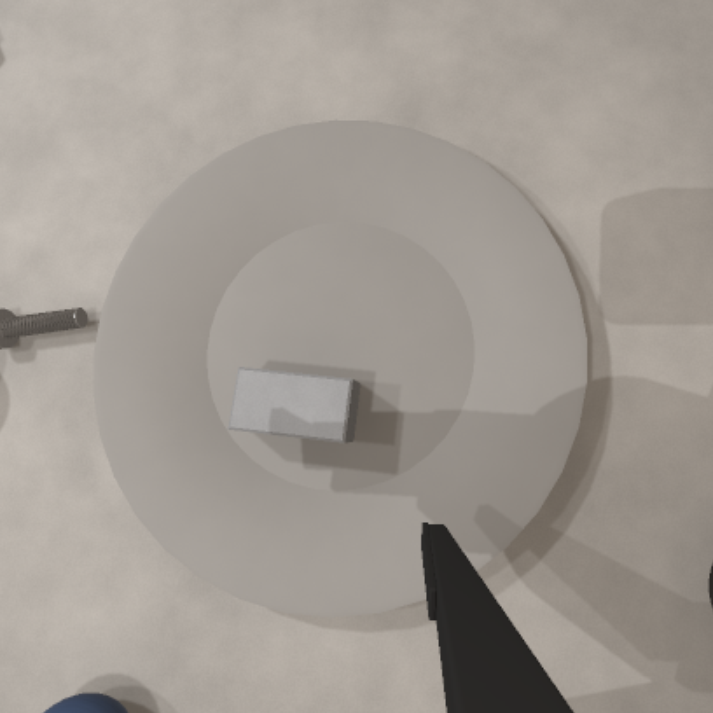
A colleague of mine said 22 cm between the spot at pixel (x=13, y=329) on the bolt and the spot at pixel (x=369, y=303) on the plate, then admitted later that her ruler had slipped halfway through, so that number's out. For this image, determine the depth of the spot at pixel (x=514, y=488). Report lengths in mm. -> 229 millimeters
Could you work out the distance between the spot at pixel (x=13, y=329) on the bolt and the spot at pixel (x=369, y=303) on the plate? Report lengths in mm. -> 167 millimeters
